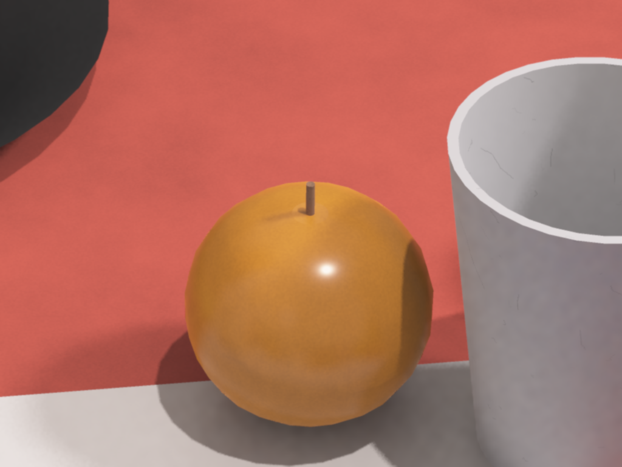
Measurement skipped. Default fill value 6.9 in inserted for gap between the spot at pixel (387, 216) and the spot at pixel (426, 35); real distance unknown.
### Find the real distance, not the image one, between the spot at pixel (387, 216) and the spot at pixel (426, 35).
About 7.6 in, straight-line.

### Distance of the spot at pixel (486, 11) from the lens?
Its depth is about 37.5 in.

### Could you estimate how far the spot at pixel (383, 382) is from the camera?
Its depth is about 29.6 in.

